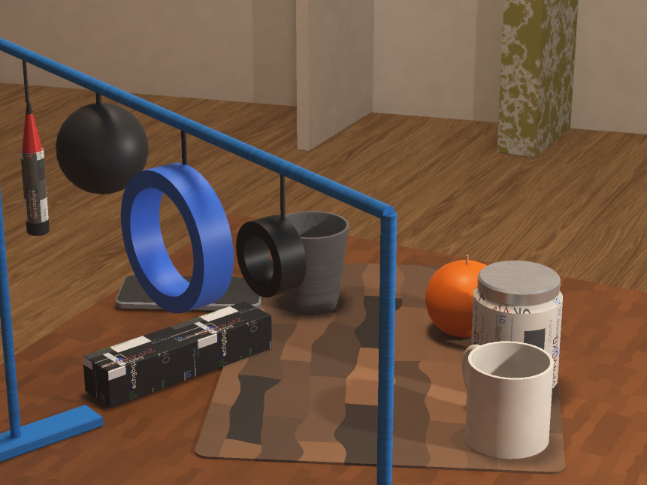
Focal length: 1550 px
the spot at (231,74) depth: 186.2 inches
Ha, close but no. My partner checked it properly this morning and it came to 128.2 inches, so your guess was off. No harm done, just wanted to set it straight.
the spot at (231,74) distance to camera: 128.2 inches
